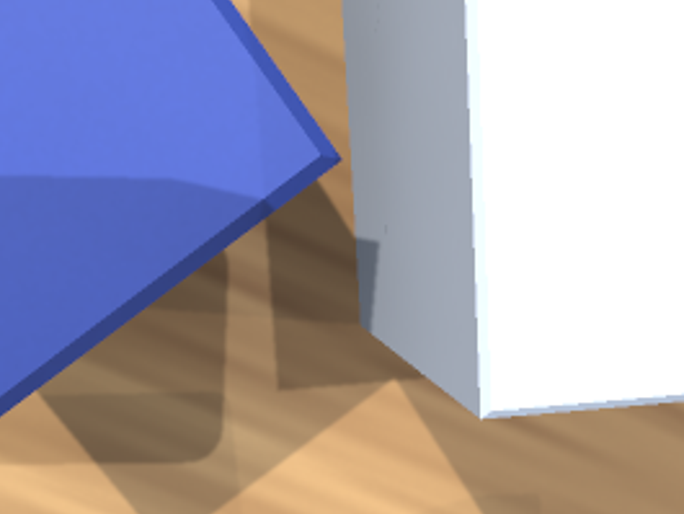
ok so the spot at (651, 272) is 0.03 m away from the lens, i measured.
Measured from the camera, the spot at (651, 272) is 0.03 m away.
